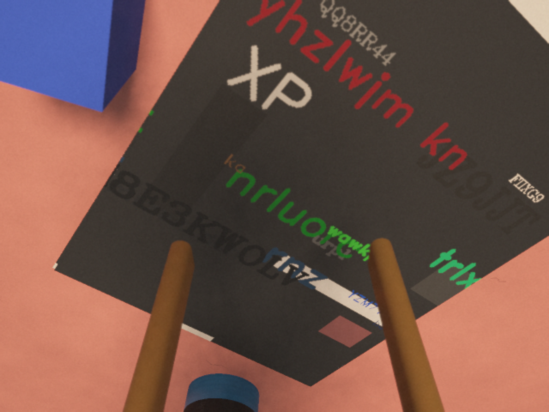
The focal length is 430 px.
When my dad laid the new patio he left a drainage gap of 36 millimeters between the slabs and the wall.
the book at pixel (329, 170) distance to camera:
153 millimeters
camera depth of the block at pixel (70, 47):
108 millimeters
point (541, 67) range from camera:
128 millimeters
